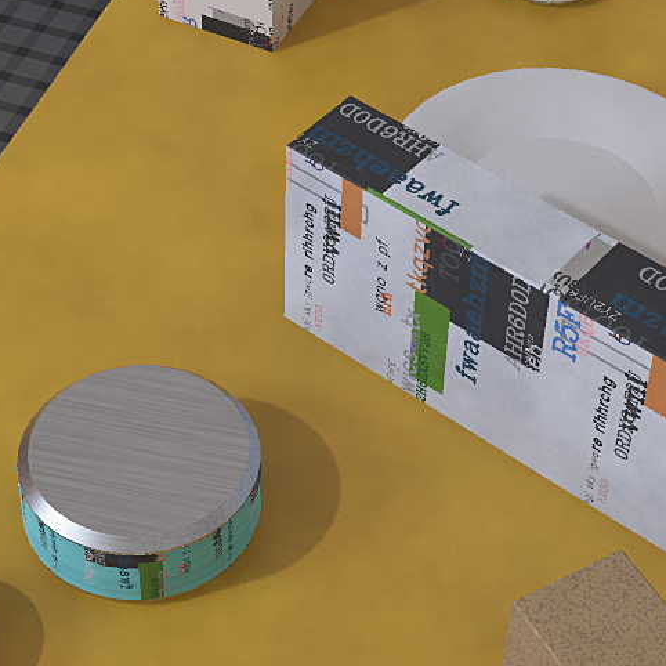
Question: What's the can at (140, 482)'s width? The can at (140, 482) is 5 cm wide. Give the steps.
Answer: Actual size ~ 5.0 cm (as stated)
Answer: 5.0 cm
